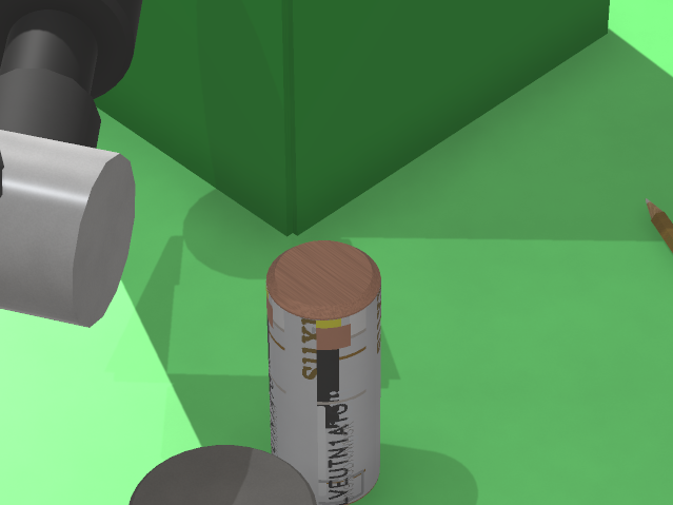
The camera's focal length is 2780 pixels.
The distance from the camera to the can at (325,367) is 128.3 cm.
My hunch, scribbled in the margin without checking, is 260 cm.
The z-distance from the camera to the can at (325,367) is 128.3 cm.
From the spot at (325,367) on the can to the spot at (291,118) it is 20.6 cm.
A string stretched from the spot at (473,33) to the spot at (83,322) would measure 47.6 cm.
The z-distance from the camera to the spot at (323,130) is 147 cm.
